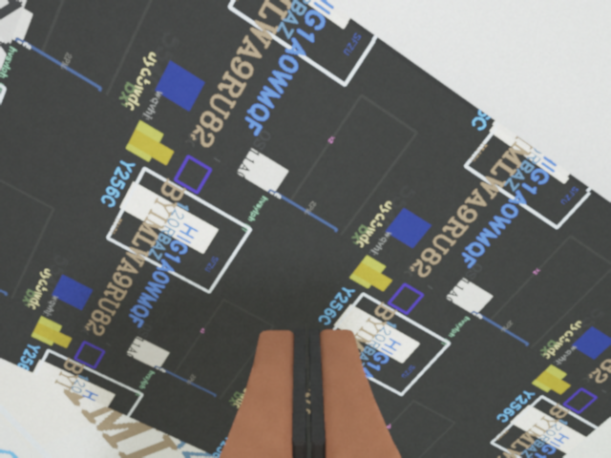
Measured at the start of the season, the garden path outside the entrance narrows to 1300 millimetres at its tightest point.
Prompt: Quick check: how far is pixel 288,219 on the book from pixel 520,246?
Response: Around 54 millimetres.

